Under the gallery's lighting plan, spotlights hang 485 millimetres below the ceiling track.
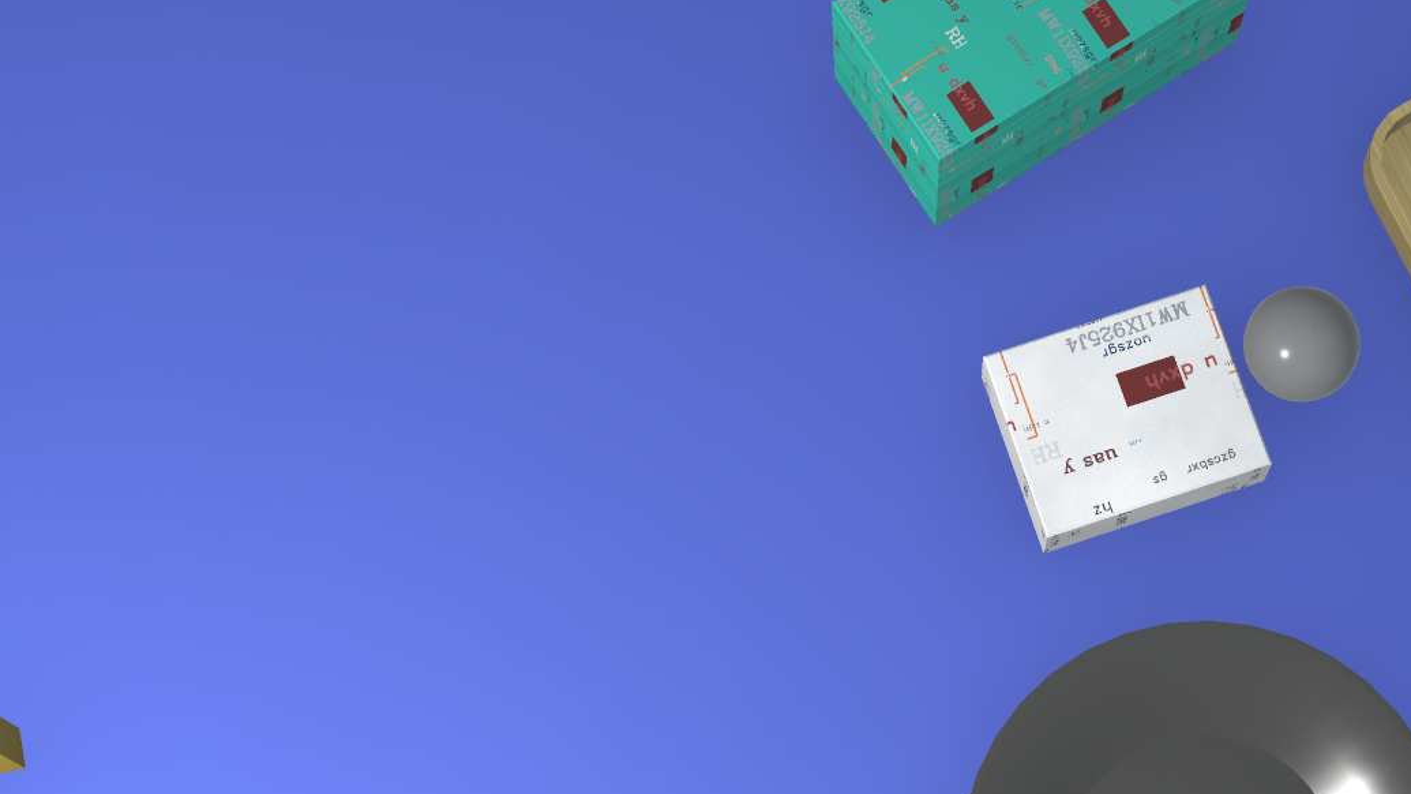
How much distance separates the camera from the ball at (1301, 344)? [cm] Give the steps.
True span ≈ 3.9 cm
Edges: (1243, 344), (1359, 344)
Span in the image = 1359 - 1243 = 116 px
Focal length ≈ 3460 px
Distance from the camera = focal length * true span / span in the image = 3460 * 3.9 / 116 = 116.3 cm
